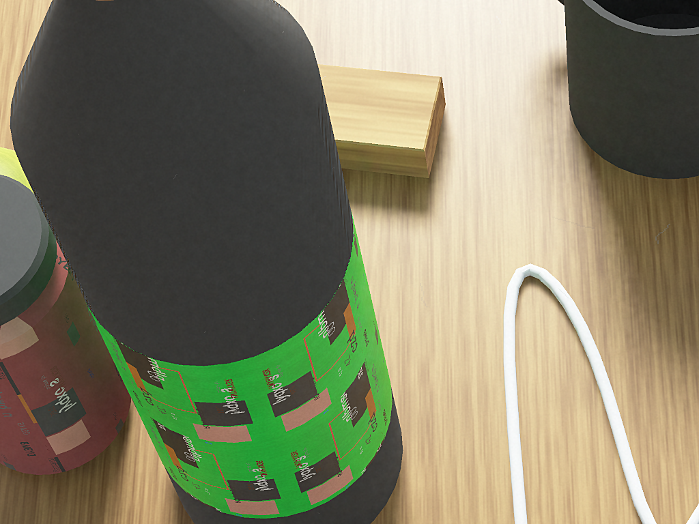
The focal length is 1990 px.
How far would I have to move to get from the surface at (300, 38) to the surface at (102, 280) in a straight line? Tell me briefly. Taking depth into account, the surface at (300, 38) and the surface at (102, 280) are 0.09 metres apart.
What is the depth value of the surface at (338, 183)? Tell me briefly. Relative to the camera, the surface at (338, 183) sits at a depth of 0.586 metres.
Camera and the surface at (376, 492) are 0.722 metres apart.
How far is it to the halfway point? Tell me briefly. That would be 0.361 metres.
